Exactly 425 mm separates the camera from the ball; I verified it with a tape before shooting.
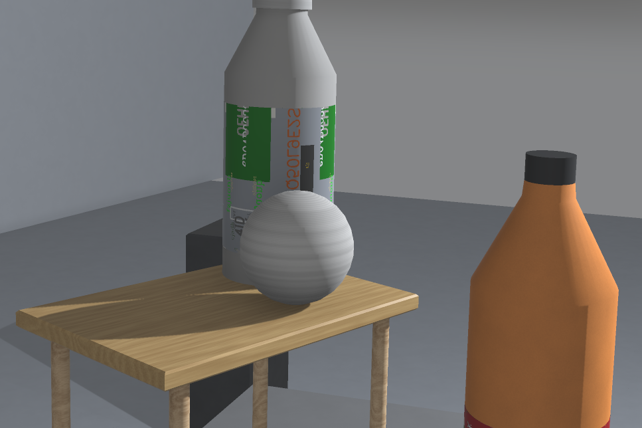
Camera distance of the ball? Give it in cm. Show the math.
Distance from the camera ≈ 42.5 cm (as stated)
No estimate is needed, so the answer is 42.5 cm.
